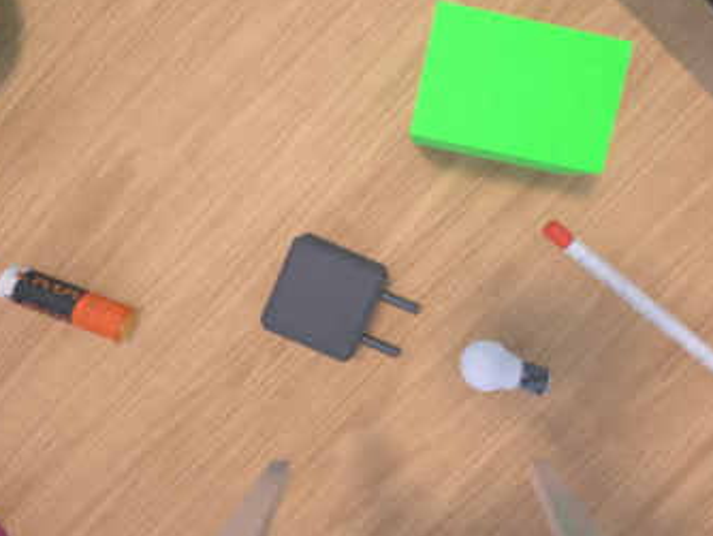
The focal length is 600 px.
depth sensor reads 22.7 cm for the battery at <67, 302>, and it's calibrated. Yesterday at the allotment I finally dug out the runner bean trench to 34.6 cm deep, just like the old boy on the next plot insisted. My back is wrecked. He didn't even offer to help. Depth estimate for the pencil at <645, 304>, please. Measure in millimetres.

212

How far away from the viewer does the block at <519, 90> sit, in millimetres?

161

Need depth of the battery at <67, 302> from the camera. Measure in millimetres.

227

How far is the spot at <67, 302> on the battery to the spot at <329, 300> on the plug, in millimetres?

95

